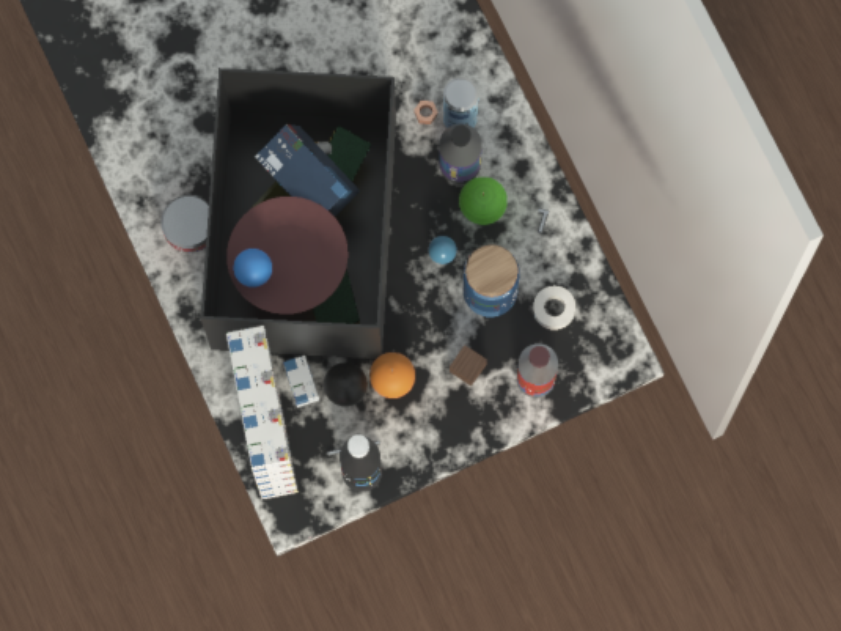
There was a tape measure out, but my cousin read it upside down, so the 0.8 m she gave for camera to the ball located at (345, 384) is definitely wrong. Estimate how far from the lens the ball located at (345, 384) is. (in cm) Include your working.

True span ≈ 6.3 cm
Opposite edges: (324, 383), (367, 383)
Span in the image = 367 - 324 = 43 px
Focal length ≈ 3110 px
Depth = focal length * true span / span in the image = 3110 * 6.3 / 43 = 455.7 cm
